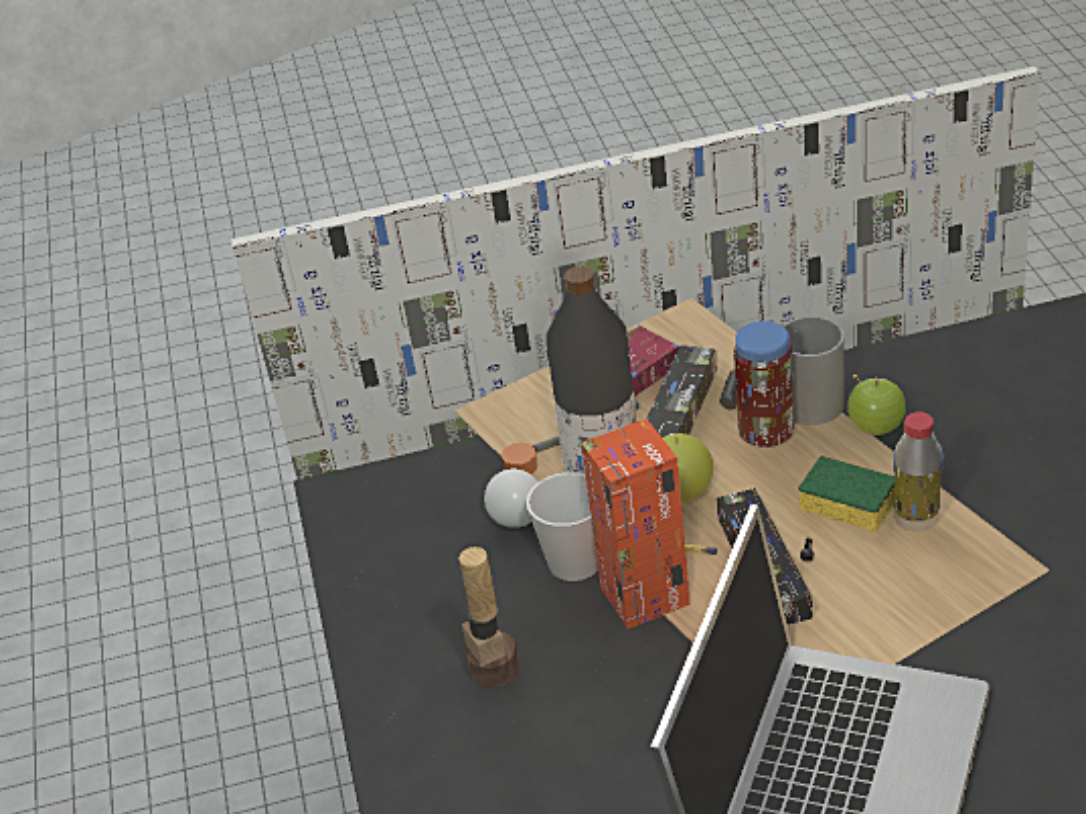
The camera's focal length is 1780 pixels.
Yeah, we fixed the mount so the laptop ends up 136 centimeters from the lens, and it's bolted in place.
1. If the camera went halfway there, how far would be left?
68 centimeters.
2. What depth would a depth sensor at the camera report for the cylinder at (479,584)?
139 centimeters.
